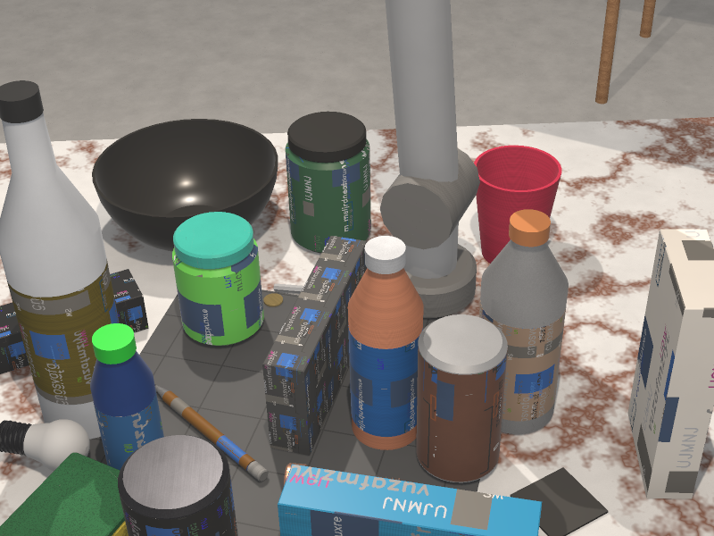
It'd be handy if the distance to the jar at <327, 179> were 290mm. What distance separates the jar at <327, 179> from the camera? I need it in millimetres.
~1062mm

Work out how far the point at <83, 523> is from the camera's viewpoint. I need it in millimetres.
~804mm

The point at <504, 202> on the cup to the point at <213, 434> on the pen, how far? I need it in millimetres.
~345mm

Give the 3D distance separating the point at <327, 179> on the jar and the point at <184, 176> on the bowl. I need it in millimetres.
~211mm

